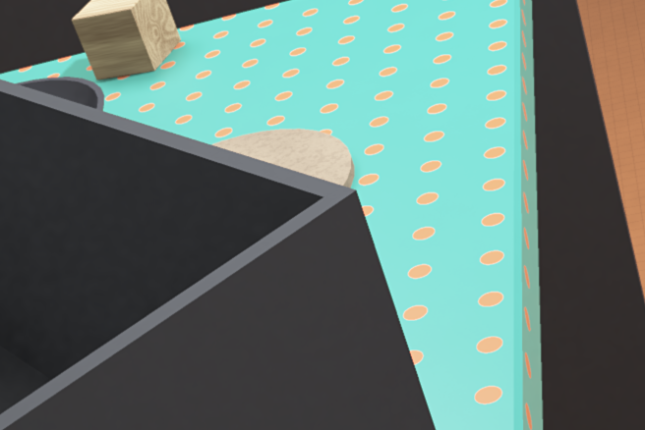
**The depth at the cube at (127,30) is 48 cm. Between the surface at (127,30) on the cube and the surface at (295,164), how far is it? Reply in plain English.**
Measured in 3D, the distance from the surface at (127,30) on the cube to the surface at (295,164) is 12.6 cm.

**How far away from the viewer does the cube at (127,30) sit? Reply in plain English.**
The distance from the camera to the cube at (127,30) is 48 cm.

